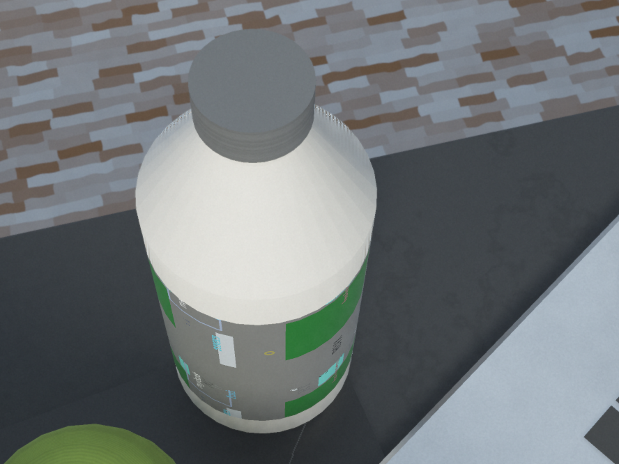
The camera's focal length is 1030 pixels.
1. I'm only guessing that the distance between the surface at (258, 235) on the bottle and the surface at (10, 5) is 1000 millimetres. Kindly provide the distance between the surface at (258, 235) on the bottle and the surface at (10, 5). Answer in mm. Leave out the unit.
1118
